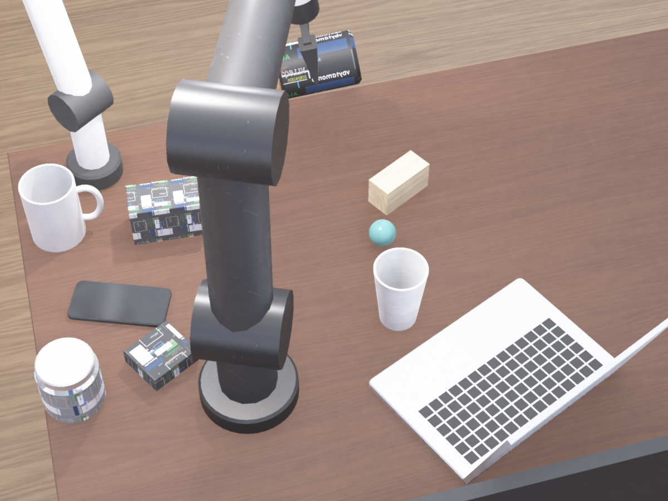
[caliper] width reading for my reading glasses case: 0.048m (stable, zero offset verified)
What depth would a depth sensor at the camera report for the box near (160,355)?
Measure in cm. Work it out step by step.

True size ~ 8.5 cm
Opposite edges: (137, 373), (184, 338)
Apparent size = sqrt((184 - 137)**2 + (373 - 338)**2) = 59 px
Focal length ~ 1230 px
Depth = focal length * true size / apparent size = 1230 * 8.5 / 59 = 177.2 cm
